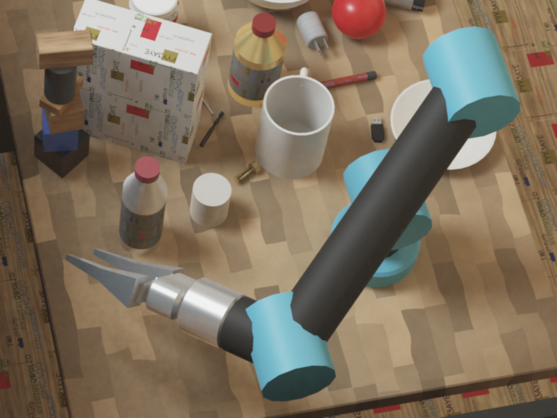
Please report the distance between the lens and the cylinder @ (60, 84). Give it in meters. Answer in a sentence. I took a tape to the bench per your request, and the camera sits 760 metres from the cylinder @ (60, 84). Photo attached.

Roughly 2.47 metres. The 760 metres figure must have the wrong number or unit.

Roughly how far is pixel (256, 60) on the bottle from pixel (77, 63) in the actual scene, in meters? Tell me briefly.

They're about 0.27 metres apart.

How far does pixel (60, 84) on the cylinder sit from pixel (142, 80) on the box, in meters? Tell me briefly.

Around 0.11 metres, point to point.

